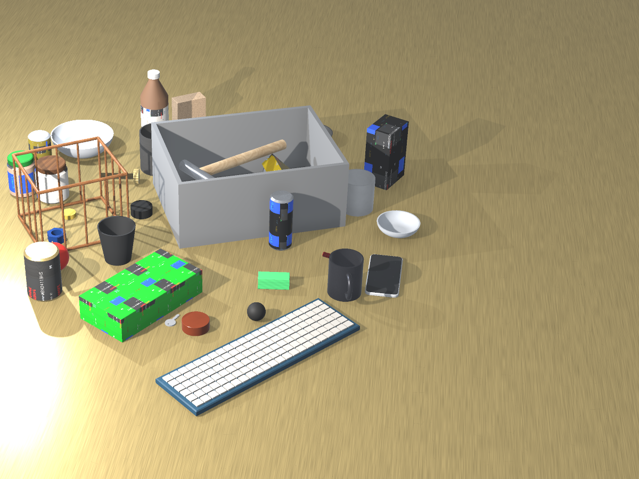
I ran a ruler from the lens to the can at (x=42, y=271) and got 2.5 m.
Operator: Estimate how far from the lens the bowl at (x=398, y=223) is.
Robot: 2.83 m
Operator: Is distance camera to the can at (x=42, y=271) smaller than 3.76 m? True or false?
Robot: True
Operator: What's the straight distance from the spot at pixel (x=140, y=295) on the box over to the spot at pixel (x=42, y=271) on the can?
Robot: 0.2 m
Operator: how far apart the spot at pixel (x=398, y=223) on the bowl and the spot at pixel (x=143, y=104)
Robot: 0.66 m
